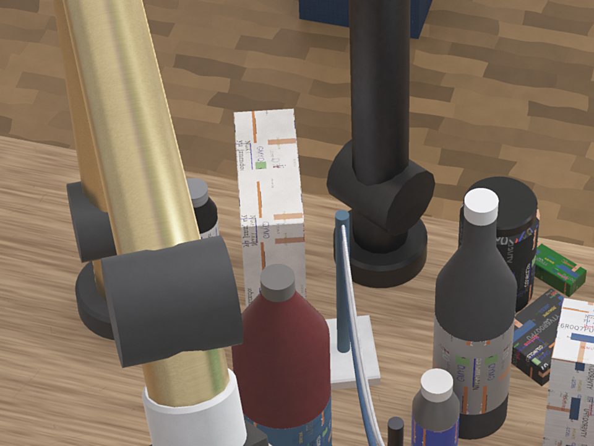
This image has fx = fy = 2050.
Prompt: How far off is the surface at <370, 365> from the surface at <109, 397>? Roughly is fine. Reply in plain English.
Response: Taking depth into account, the surface at <109, 397> and the surface at <370, 365> are 27 cm apart.

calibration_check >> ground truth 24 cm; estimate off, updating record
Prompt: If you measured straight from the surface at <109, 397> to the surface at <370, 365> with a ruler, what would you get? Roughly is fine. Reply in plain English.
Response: From the surface at <109, 397> to the surface at <370, 365> it is 24 cm.

